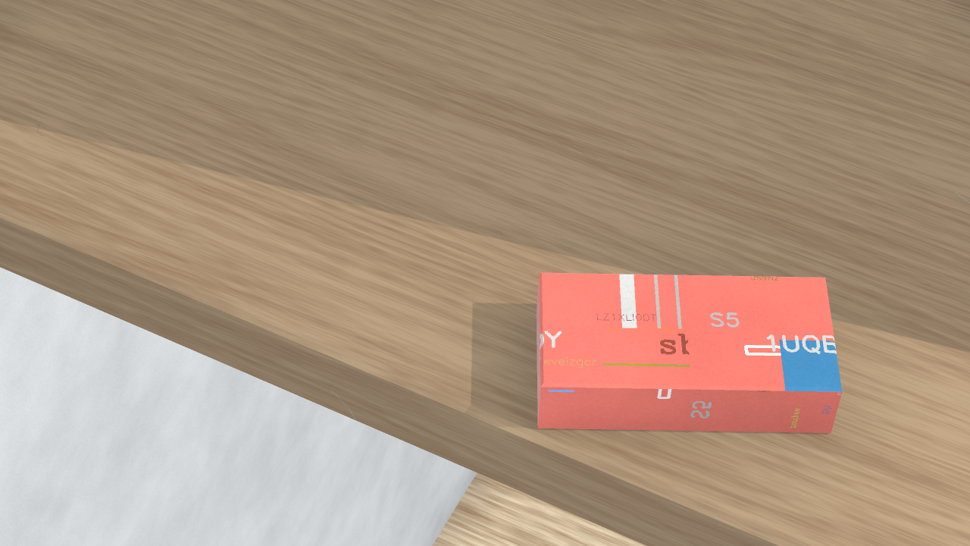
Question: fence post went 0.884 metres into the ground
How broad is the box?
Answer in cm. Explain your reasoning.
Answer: Distance from the camera ~ 51.0 cm
Opposite edges: (687, 430), (690, 275)
Size in the image = sqrt((690 - 687)**2 + (430 - 275)**2) = 155 px
Focal length ~ 1850 px
True size = distance from the camera * size in the image / focal length = 51.0 * 155 / 1850 = 4.3 cm
